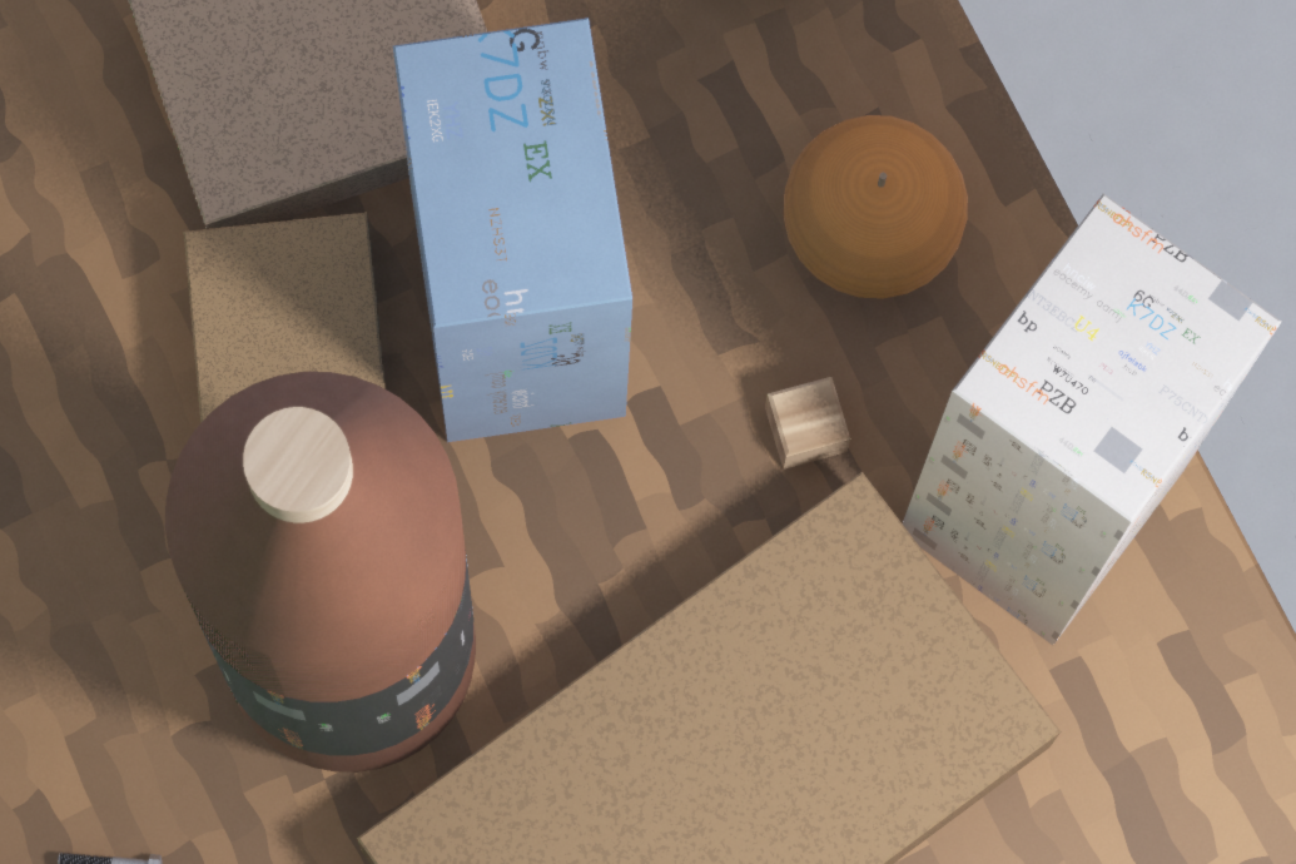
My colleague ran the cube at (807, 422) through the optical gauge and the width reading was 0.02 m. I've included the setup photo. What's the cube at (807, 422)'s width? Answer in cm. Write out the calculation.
Actual size = 2.0 cm, as given
So the width is 2.0 cm.
